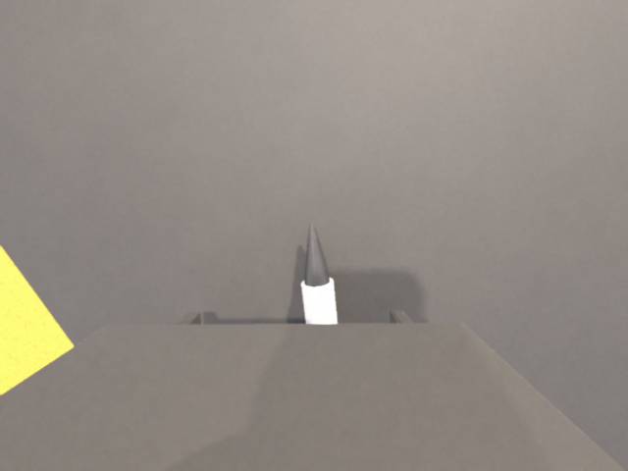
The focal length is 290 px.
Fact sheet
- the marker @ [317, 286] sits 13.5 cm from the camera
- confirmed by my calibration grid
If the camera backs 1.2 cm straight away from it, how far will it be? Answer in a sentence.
It works out to 14.7 cm.
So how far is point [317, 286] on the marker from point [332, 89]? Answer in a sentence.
It comes to 9.1 cm.
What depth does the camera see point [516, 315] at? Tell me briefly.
Depth: 14.8 cm.
